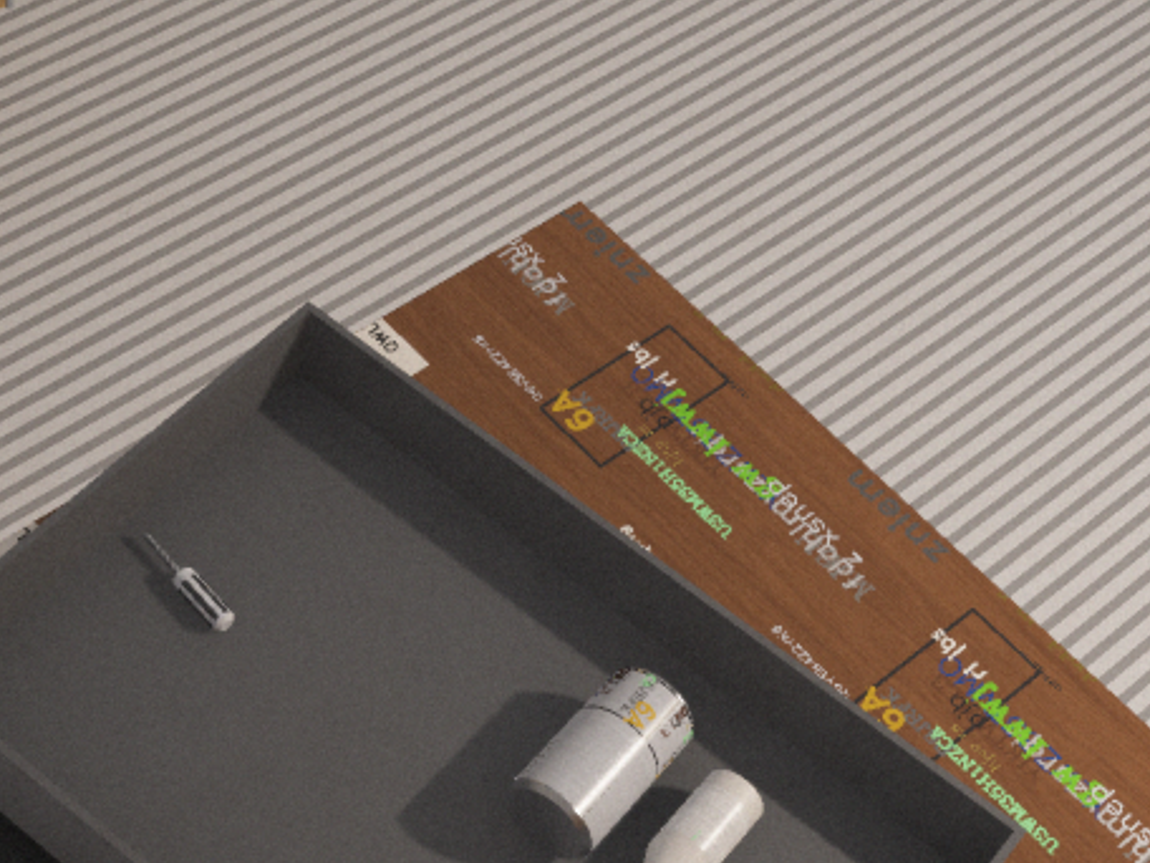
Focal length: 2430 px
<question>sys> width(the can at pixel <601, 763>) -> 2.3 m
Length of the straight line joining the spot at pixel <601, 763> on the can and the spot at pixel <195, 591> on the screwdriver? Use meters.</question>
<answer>About 0.29 m, straight-line.</answer>
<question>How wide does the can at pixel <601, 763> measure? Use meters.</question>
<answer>2.3 m can't be right. It looks like about 0.06 m.</answer>
